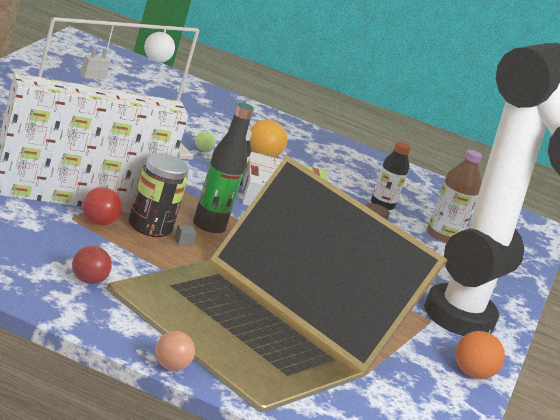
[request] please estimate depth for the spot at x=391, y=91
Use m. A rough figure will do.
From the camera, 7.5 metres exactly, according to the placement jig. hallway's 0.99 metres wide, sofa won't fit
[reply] 7.5 metres
